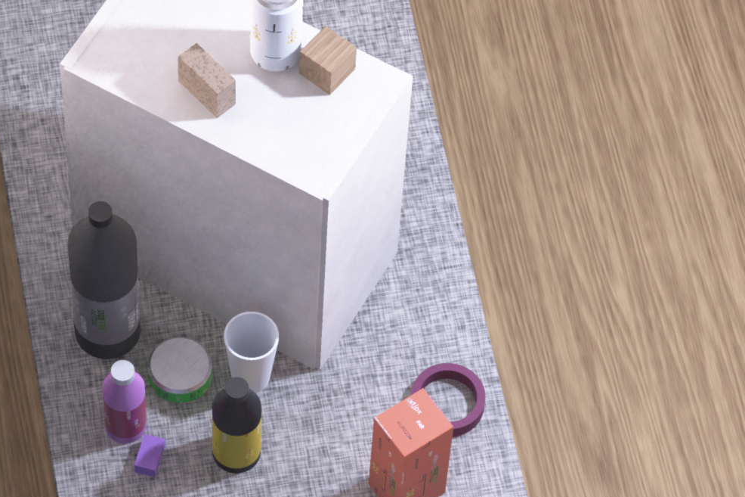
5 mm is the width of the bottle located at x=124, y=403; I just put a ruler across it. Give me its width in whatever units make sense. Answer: I think there's been a mix-up: it looks like 5 cm, not 5 mm.
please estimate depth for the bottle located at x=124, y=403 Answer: 443 cm
